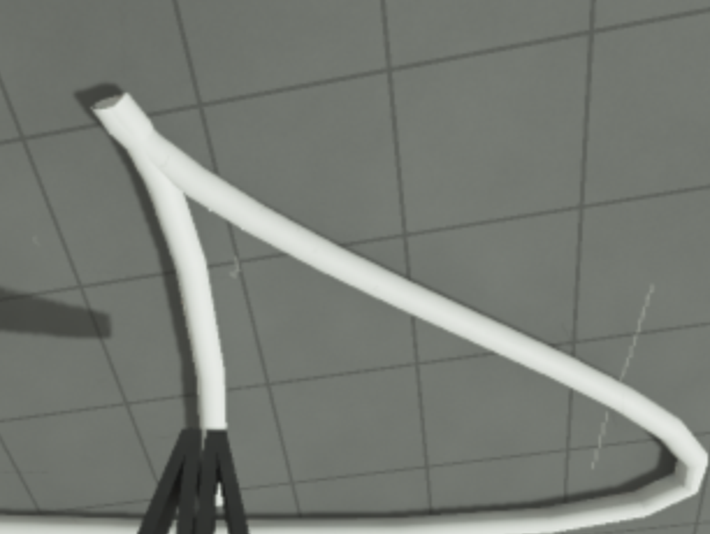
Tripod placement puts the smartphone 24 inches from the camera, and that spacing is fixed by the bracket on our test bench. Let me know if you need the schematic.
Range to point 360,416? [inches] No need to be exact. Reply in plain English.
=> The camera is 7 inches from point 360,416.
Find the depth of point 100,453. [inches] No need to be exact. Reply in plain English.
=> Somewhere near 7 inches.
